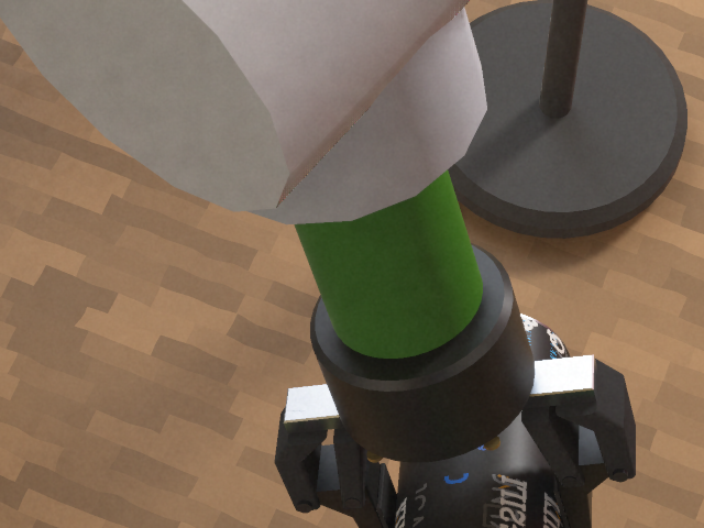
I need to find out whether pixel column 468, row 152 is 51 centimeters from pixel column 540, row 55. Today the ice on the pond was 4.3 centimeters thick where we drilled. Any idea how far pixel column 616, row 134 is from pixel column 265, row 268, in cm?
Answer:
15.4
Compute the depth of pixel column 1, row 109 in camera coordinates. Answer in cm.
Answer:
104.1
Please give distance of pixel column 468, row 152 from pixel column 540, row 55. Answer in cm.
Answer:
5.6
